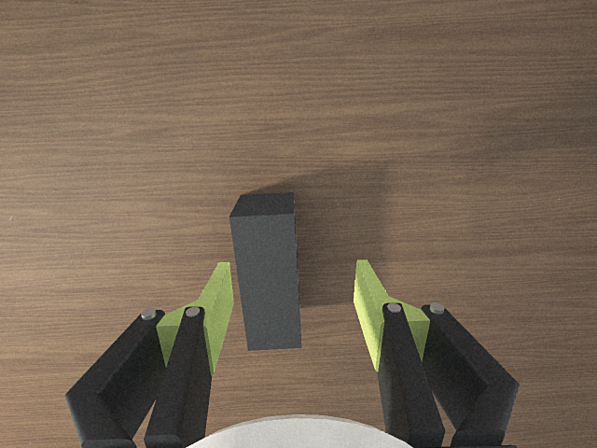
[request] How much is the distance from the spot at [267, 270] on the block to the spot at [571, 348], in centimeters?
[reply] 31.1 cm
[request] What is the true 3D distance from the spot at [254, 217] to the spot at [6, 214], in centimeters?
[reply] 19.8 cm
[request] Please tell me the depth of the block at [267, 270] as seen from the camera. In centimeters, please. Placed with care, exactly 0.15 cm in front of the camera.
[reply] About 20.1 cm, going by the photo. Is 0.15 cm a typo?
